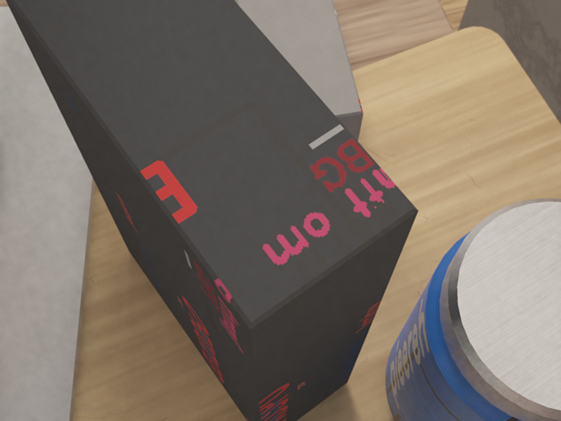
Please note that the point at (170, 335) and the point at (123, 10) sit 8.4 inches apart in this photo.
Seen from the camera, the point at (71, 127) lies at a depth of 10.8 inches.
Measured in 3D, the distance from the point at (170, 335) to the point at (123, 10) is 8.4 inches.
